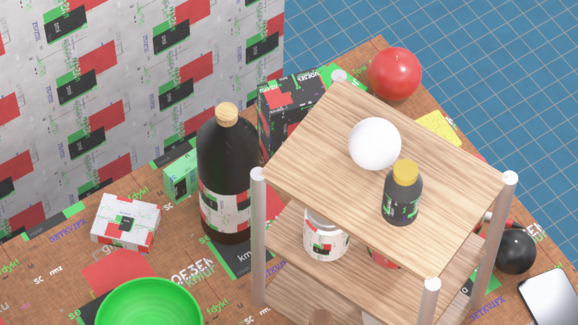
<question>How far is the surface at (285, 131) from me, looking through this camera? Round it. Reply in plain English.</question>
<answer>Somewhere near 240 centimetres.</answer>
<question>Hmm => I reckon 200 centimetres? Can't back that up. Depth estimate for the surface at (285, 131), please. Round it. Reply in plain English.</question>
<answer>240 centimetres.</answer>
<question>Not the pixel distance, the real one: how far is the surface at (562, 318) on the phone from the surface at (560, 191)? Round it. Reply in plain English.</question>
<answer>Roughly 90 centimetres.</answer>
